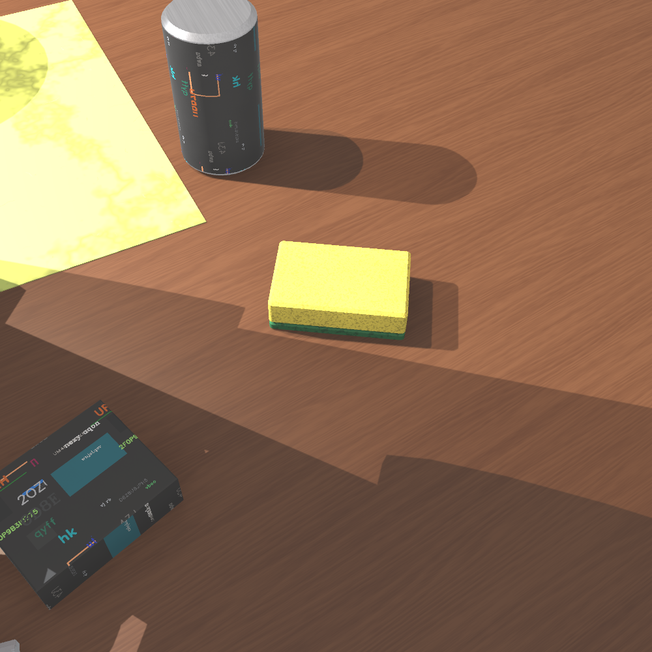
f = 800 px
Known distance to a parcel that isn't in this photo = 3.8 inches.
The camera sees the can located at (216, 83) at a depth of 21.8 inches.
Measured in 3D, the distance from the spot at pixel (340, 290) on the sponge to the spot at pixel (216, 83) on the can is 6.8 inches.
